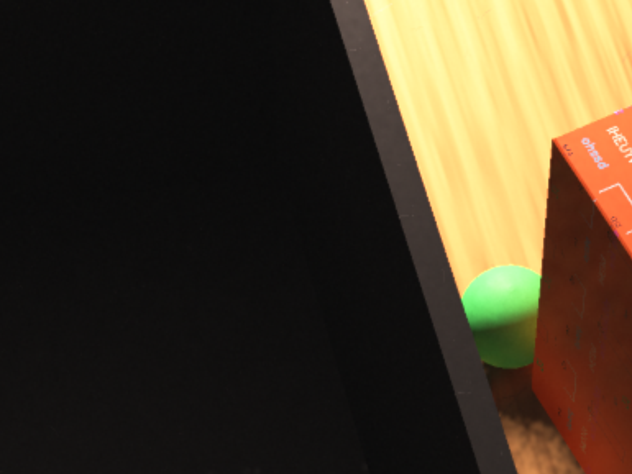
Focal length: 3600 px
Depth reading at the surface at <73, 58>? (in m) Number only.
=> 1.33
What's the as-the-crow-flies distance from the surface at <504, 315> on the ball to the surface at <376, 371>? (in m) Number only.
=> 0.09
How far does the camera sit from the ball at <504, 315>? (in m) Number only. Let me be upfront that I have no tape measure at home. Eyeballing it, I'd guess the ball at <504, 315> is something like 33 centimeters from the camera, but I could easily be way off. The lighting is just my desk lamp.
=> 1.33
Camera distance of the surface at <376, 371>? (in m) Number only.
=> 1.26
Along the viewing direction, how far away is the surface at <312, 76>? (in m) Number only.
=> 1.26
